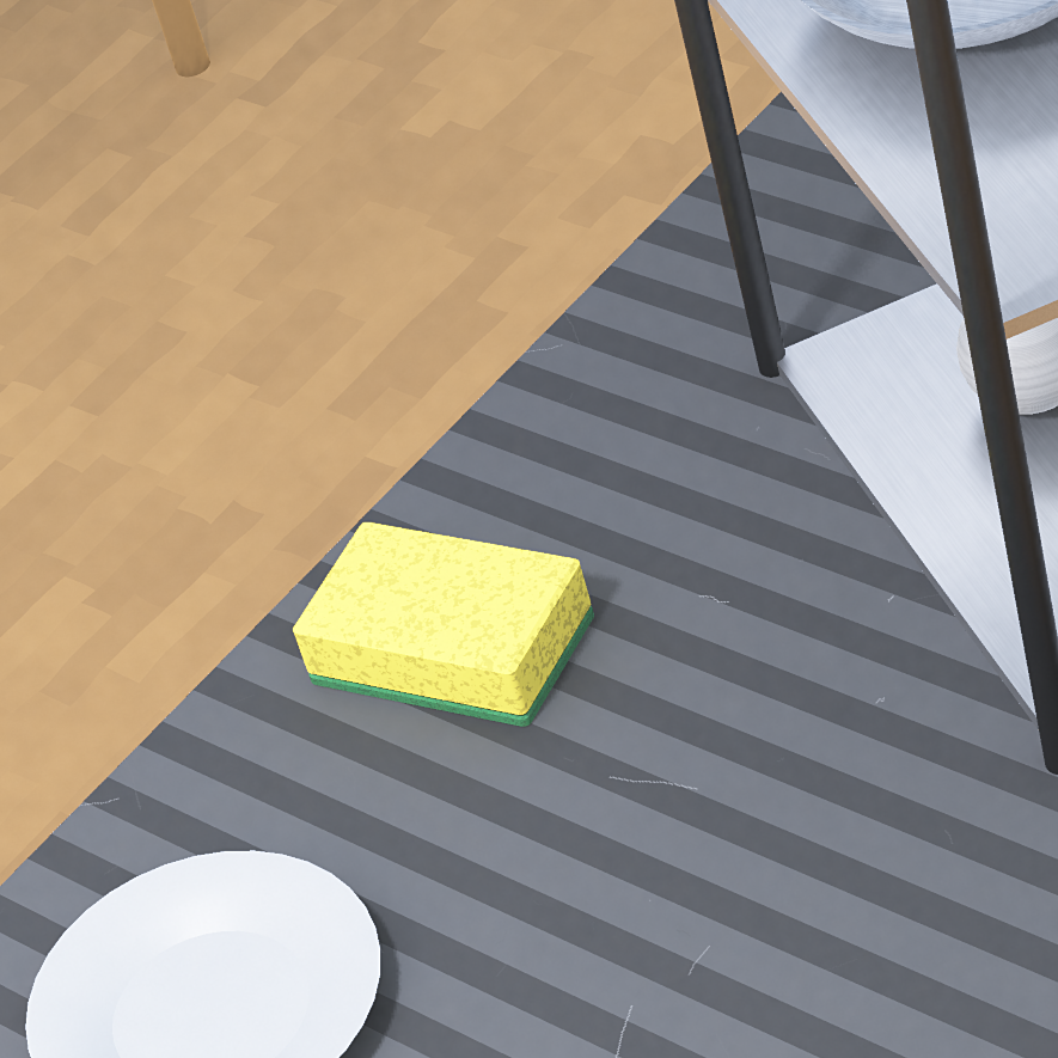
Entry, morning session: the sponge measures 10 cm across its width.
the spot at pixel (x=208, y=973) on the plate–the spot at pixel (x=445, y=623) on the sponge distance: 24 cm.
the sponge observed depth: 219 cm.
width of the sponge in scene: 10 cm.
